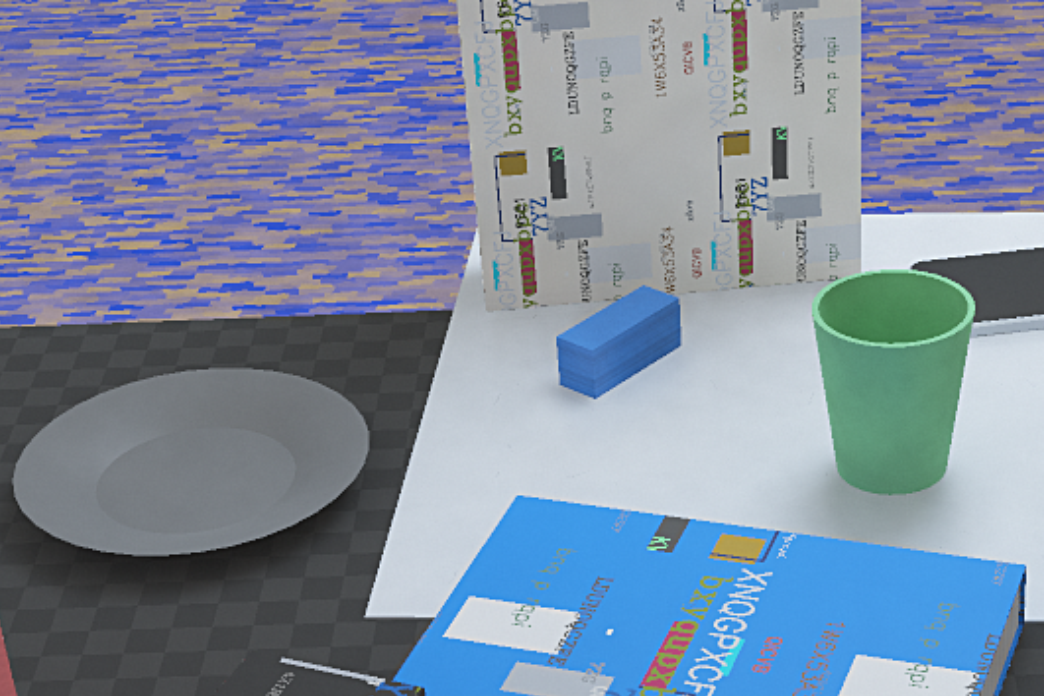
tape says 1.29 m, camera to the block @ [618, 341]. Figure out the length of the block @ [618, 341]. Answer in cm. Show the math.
Distance from the camera = 129.0 cm (given)
Edges: (559, 377), (679, 305)
Size in the image = √((679 − 559)² + (377 − 305)²) = 140 px
Focal length ≈ 2560 px
True size = distance from the camera × size in the image ÷ focal length = 129.0 × 140 ÷ 2560 = 7.1 cm
